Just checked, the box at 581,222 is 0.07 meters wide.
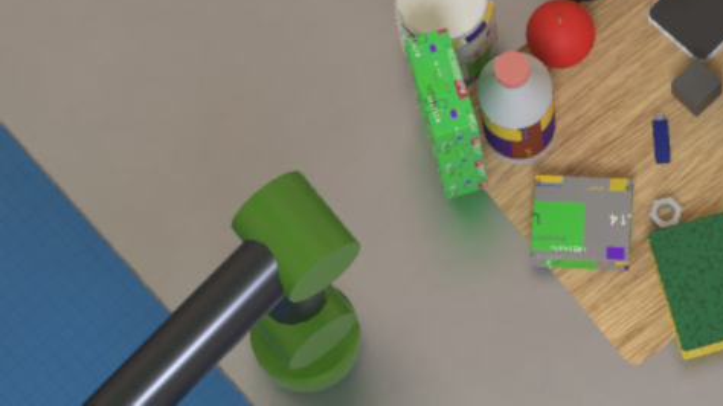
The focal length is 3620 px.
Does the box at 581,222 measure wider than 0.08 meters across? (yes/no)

No.

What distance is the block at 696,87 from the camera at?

2.63 meters.

